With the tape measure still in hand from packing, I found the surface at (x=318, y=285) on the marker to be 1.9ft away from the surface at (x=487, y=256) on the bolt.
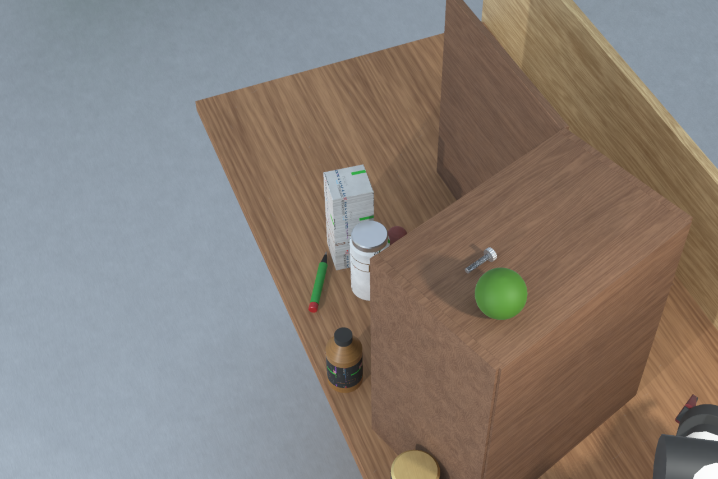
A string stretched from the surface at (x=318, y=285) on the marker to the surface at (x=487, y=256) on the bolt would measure 1.9ft.
